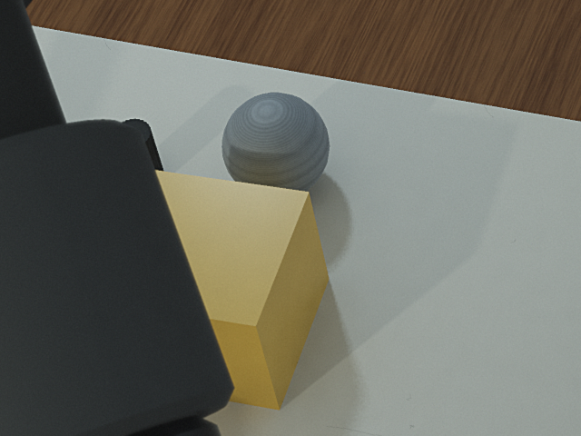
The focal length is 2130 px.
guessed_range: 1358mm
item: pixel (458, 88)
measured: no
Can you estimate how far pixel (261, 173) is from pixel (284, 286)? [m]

0.068

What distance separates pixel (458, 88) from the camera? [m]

1.735

